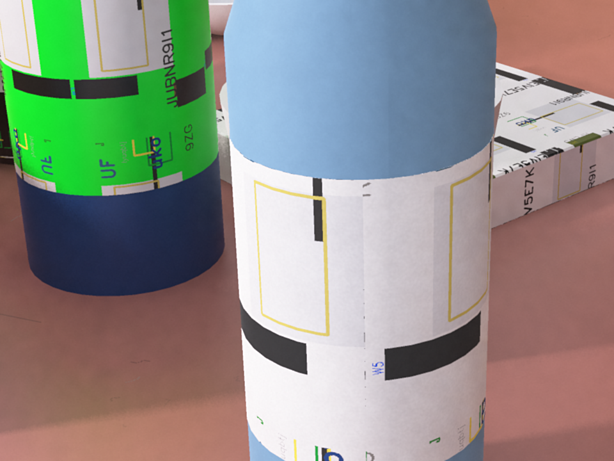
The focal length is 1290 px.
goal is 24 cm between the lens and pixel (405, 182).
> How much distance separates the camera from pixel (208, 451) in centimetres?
37.9 cm.
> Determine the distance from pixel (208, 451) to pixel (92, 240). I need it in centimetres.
11.1 cm.
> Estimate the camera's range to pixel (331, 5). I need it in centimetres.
25.6 cm.
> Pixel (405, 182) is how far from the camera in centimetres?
26.8 cm.
